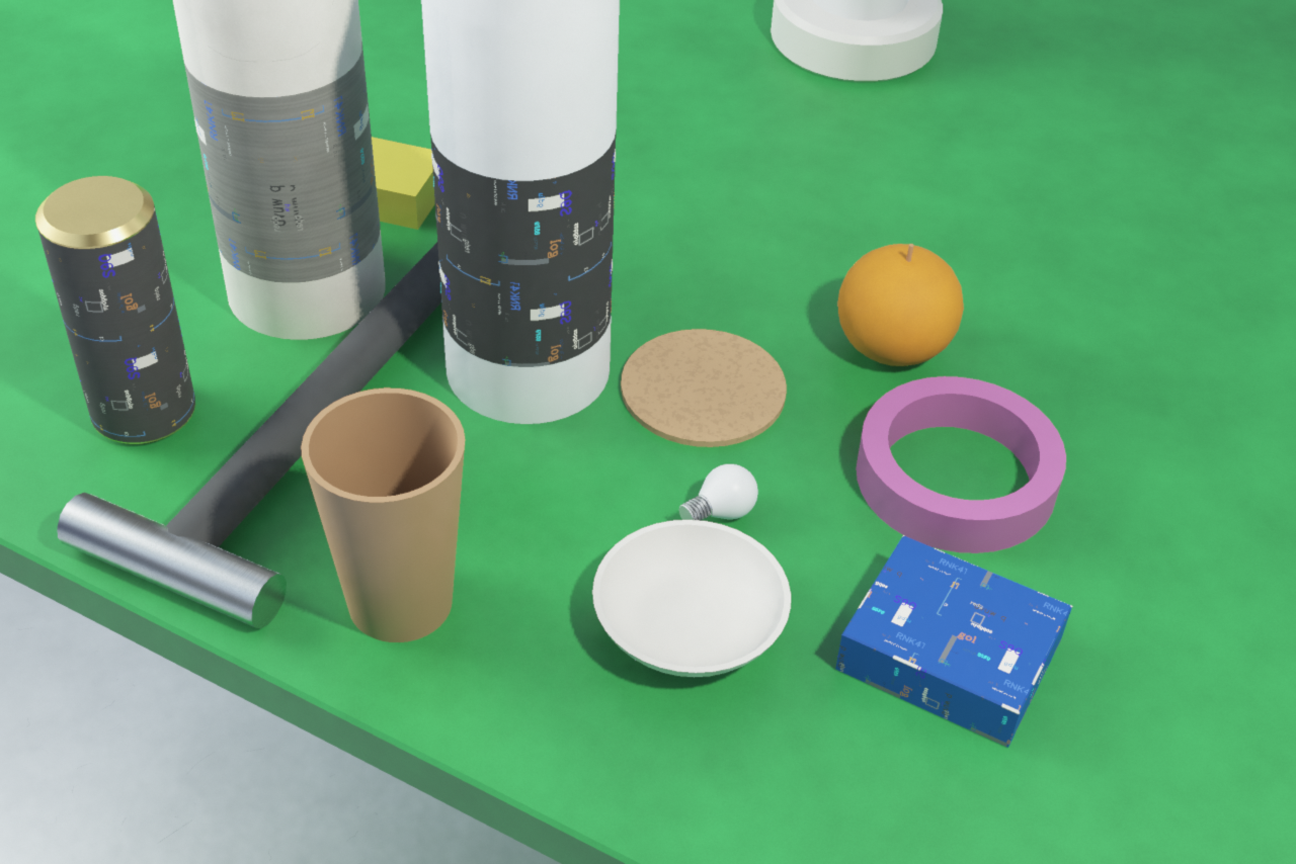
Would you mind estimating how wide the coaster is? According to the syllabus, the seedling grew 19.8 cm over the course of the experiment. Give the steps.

Depth ≈ 88.3 cm
Opposite edges: (622, 382), (785, 394)
Size in the image = √((785 - 622)² + (394 - 382)²) = 163 px
Focal length ≈ 1660 px
True size = depth × size in the image / focal length = 88.3 × 163 / 1660 = 8.7 cm
